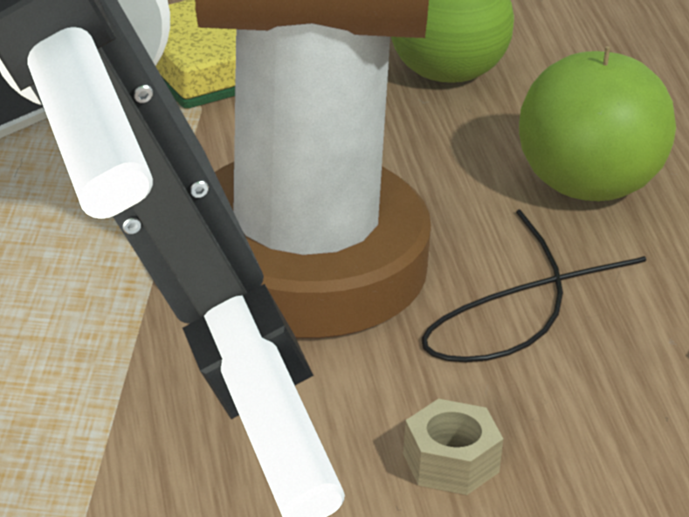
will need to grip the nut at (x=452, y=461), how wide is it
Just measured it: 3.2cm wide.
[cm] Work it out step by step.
True size = 3.2 cm (from the question)
So the width is 3.2 cm.
